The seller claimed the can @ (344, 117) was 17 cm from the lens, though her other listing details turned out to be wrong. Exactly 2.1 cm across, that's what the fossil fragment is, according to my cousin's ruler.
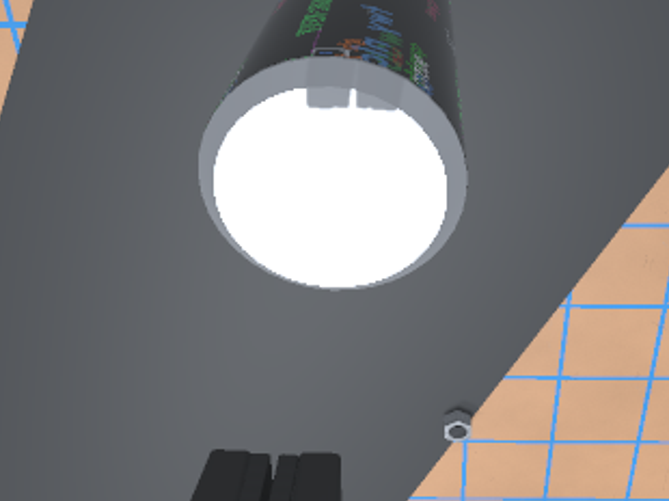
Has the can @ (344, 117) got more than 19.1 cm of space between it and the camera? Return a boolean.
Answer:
False
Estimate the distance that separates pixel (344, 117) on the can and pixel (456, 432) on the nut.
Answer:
~26.6 cm
